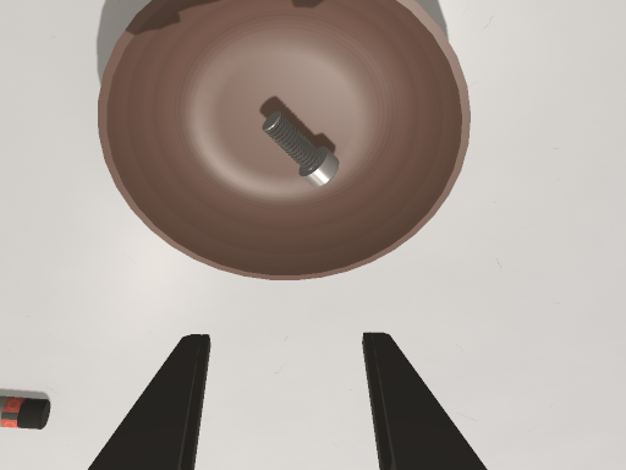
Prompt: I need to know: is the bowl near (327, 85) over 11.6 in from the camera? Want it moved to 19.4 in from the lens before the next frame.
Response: No

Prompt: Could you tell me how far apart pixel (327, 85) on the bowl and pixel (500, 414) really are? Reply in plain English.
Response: Roughly 10.8 in in a straight line.

